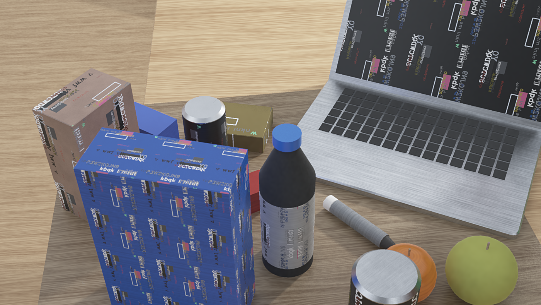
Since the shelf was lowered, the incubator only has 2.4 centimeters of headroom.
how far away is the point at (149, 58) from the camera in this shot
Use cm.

That's 116.1 centimeters.

